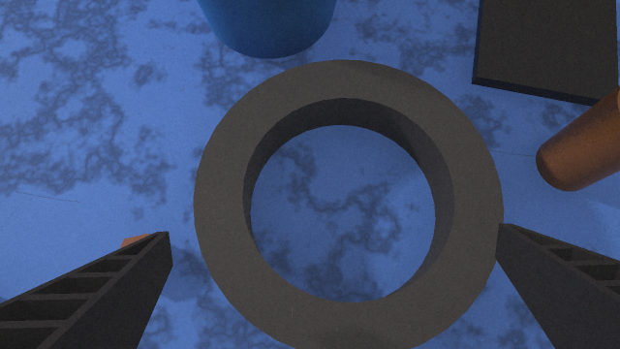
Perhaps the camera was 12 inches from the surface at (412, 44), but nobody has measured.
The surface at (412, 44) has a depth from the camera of 8 inches.
